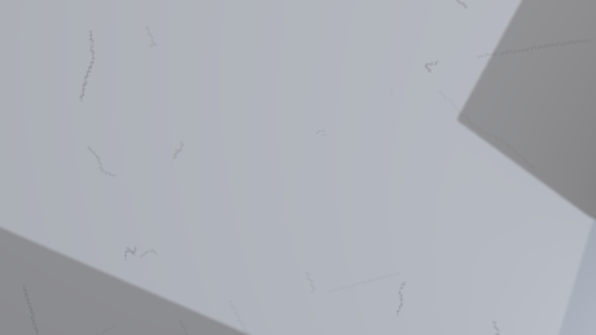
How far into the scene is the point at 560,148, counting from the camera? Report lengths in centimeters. around 17.3cm
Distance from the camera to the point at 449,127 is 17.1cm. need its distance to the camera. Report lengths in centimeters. 17.1cm
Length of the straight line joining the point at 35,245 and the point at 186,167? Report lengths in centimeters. around 3.8cm
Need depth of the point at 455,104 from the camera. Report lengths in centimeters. around 17cm
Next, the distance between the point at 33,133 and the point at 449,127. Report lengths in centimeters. around 9cm
